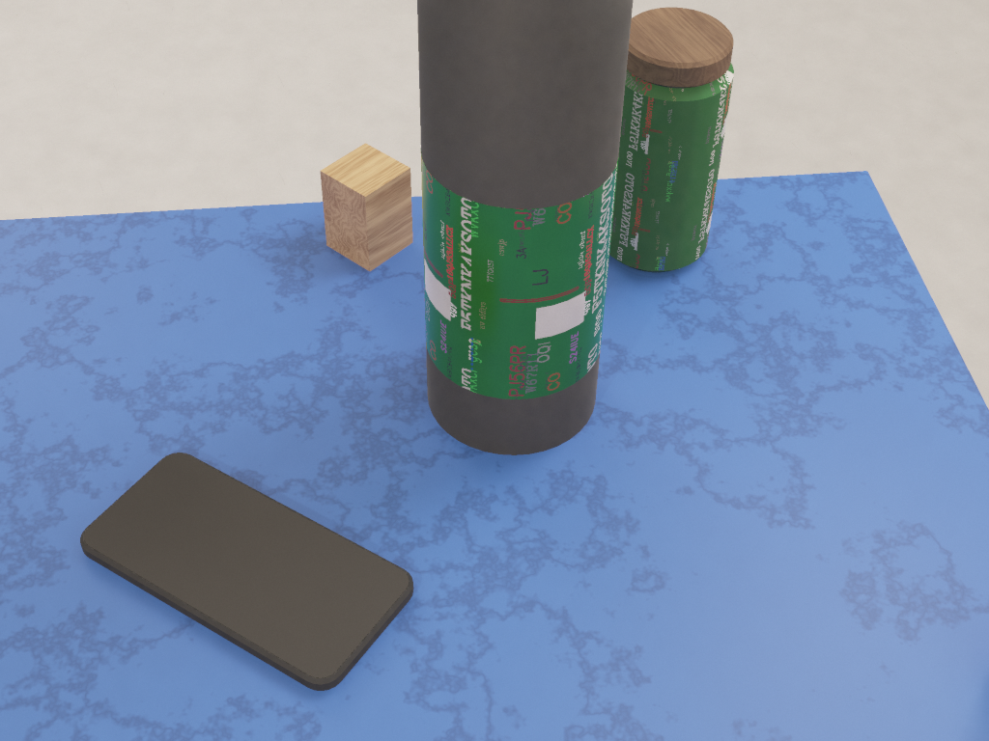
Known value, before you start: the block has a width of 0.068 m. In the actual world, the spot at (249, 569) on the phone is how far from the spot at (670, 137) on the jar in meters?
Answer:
0.422 m
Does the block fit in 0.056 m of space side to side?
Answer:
no
